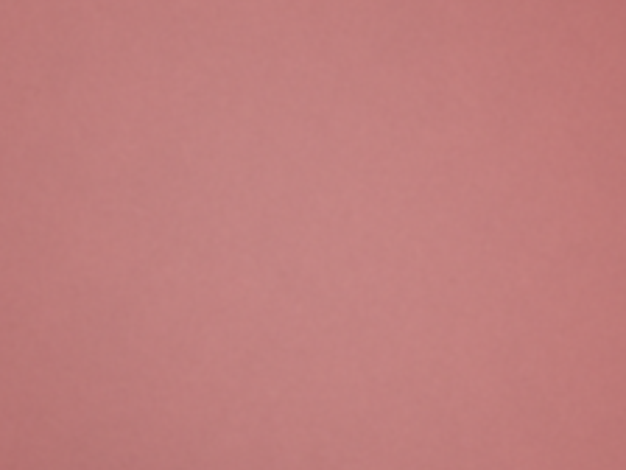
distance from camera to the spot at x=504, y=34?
It's about 12.4 inches away.
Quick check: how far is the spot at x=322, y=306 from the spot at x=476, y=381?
They're about 1.9 inches apart.
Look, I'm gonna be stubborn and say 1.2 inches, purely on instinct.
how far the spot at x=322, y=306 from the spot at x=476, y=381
About 1.9 inches apart.
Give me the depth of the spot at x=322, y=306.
11.4 inches from the camera.
